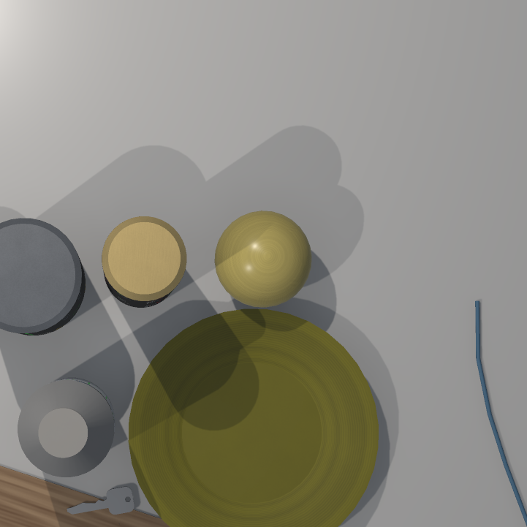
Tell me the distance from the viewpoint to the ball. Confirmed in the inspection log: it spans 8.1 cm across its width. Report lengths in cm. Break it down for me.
Physical size ≈ 8.1 cm, as given
Edge pixels: (229, 225), (297, 293)
Apparent size = √((297 − 229)² + (293 − 225)²) = 96 px
Focal length ≈ 1420 px
Depth = focal length × physical size ÷ apparent size = 1420 × 8.1 ÷ 96 = 119.8 cm
